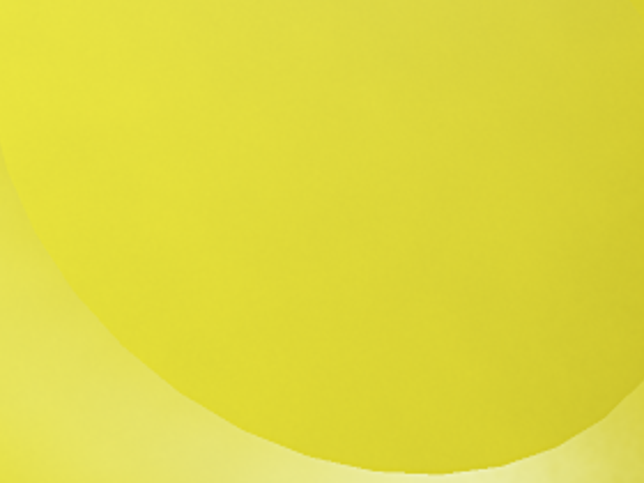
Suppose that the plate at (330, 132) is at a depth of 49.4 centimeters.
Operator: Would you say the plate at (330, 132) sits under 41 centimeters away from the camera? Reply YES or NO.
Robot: NO
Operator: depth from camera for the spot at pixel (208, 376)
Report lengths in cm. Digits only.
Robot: 46.2
